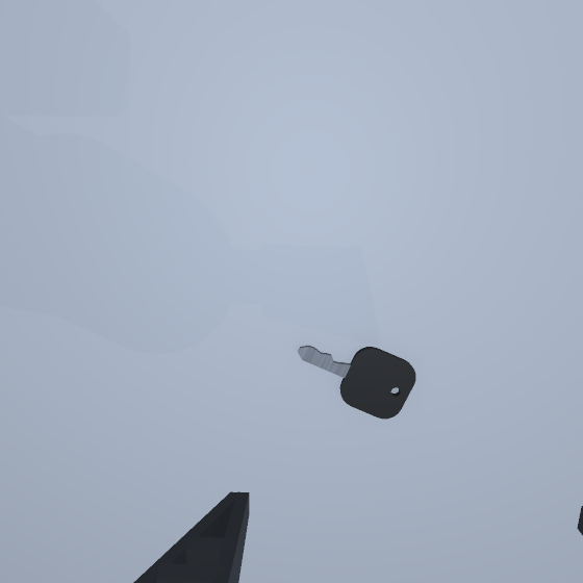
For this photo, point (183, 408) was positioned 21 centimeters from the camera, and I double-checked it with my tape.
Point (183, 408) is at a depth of 21 centimeters.
